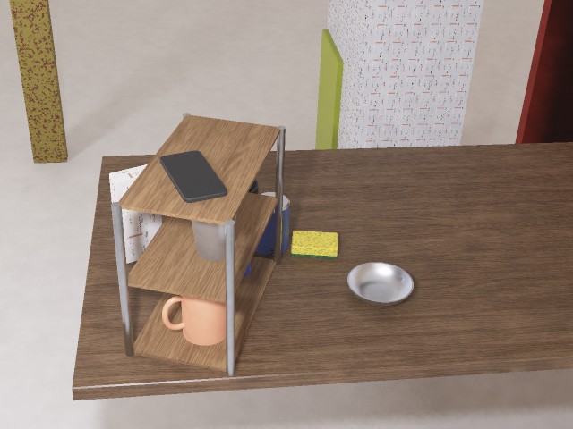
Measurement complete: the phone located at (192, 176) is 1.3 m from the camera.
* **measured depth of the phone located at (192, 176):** 1.3 m.
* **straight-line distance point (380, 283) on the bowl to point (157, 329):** 0.43 m.
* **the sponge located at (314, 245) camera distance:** 1.65 m.
